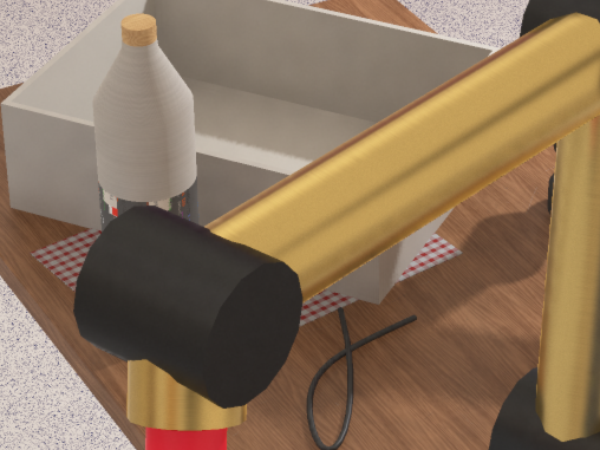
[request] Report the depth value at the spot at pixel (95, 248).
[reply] 149 cm.
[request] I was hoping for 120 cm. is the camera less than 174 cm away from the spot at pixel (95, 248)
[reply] Yes.
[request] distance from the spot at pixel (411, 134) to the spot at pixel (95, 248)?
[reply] 22 cm.
